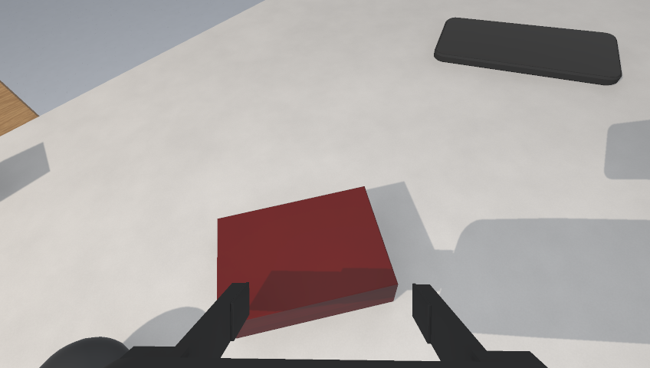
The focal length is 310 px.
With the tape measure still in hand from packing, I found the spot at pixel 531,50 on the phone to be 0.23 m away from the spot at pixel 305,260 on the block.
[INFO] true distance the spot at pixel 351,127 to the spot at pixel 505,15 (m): 0.188
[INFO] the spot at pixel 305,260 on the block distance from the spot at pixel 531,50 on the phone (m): 0.23
